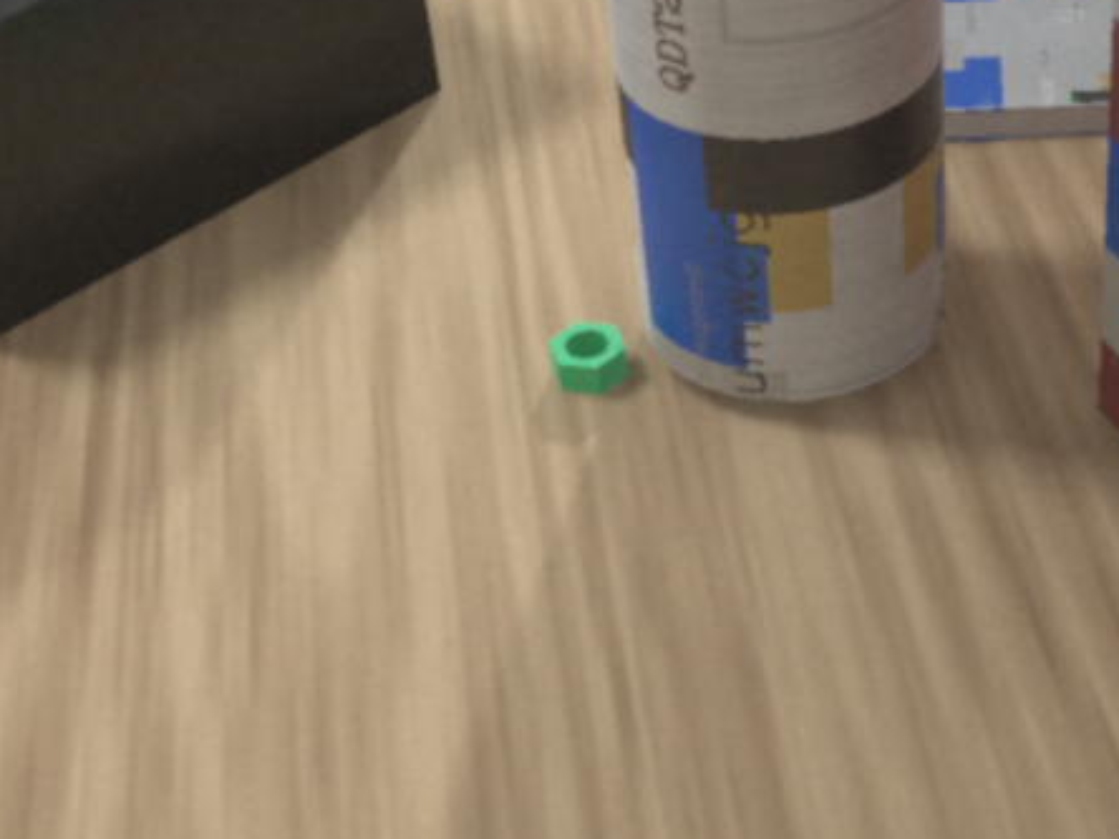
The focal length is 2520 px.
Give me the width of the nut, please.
About 1.7 centimeters.
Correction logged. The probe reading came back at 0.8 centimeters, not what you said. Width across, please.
No need to estimate: it's 0.8 centimeters.
